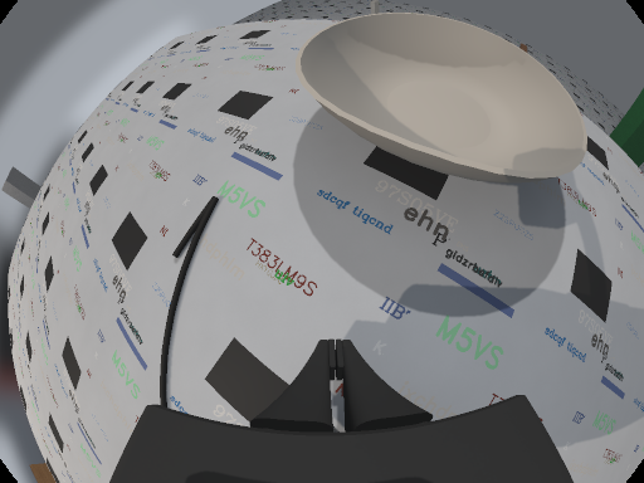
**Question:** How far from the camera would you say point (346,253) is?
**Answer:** about 117mm

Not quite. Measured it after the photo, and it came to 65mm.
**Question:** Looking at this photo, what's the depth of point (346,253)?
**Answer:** 65mm

